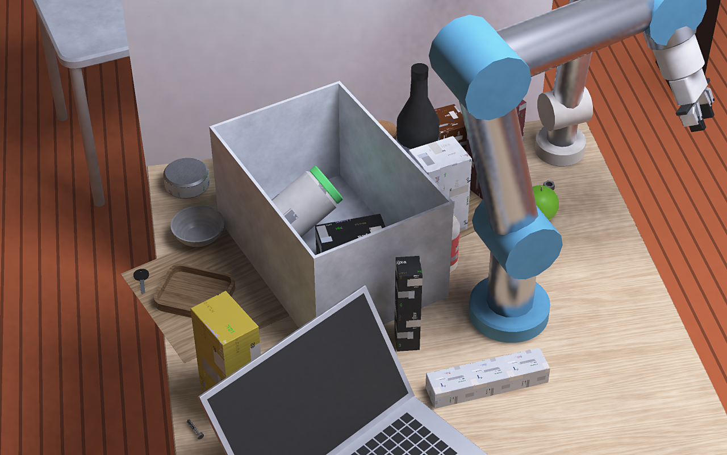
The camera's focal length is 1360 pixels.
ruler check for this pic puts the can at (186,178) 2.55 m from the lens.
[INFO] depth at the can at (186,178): 2.55 m
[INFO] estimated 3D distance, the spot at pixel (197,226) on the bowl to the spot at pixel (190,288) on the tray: 0.16 m
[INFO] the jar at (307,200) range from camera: 2.36 m
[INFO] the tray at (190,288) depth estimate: 2.38 m
